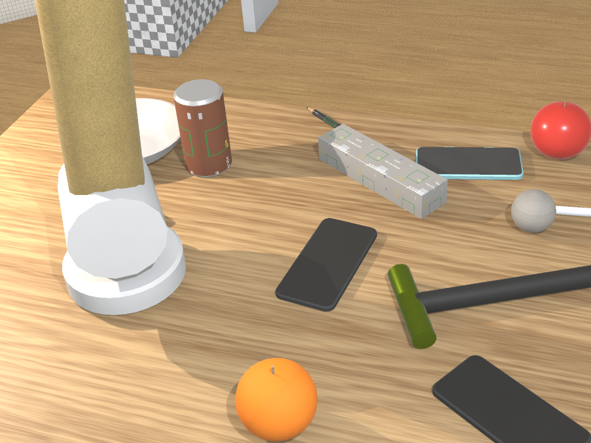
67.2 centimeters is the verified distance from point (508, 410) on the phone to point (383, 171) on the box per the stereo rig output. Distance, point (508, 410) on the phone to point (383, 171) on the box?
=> 67.2 centimeters
